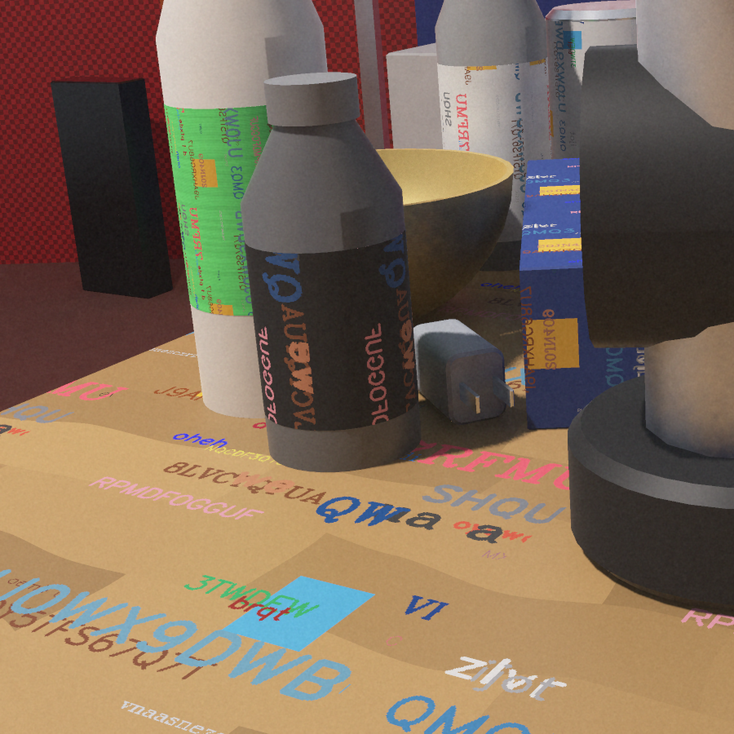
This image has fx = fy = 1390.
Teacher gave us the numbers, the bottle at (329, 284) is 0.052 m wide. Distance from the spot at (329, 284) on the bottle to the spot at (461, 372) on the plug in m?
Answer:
0.069
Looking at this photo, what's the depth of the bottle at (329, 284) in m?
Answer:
0.442
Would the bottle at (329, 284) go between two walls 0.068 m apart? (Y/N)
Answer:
Y
